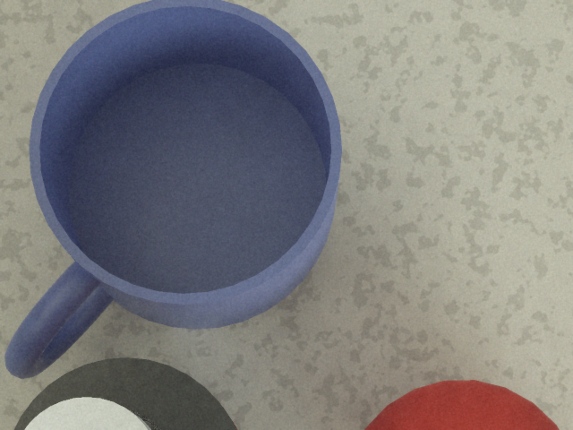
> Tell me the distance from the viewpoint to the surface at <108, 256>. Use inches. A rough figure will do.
About 25 inches from the camera.
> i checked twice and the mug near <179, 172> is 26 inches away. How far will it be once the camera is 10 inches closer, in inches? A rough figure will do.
That comes to 16 inches.
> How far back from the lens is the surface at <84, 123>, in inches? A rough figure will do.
That's 26 inches.
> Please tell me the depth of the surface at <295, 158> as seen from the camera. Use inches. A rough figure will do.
It's 26 inches away.
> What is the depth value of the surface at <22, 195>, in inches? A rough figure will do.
It's 26 inches away.
